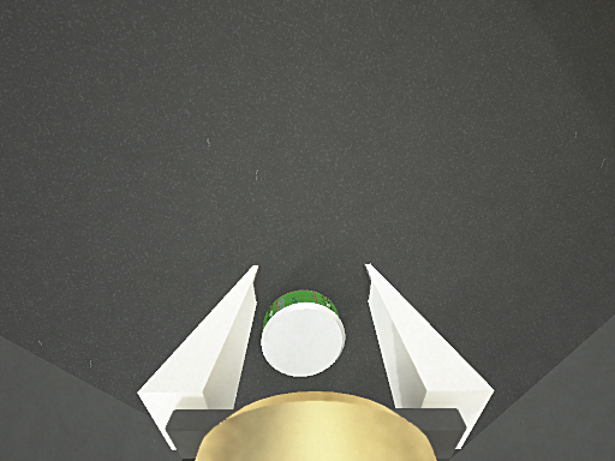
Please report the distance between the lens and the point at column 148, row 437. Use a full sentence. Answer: The camera sees the point at column 148, row 437 at a depth of 117.3cm.
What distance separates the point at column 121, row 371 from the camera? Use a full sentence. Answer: The point at column 121, row 371 sits 25.6cm from the camera.
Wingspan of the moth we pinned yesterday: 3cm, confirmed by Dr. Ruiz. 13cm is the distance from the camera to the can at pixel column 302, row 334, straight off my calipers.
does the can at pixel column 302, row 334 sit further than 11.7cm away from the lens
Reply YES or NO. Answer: YES
